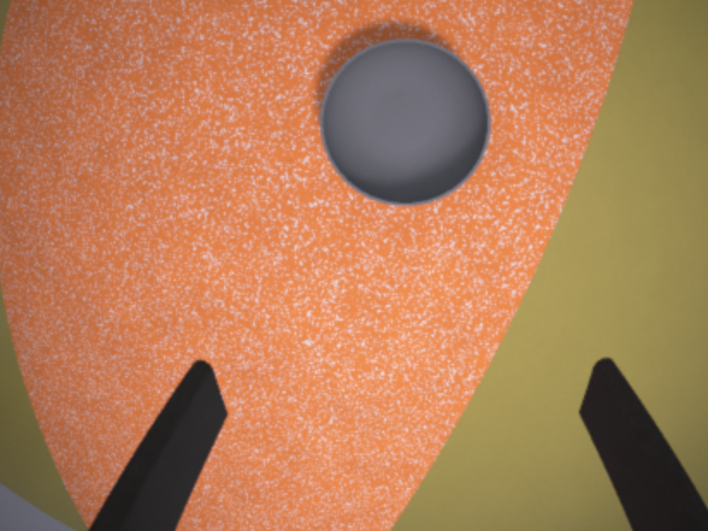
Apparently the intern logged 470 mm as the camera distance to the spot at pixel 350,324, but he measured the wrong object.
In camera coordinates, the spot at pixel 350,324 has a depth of 457 mm.
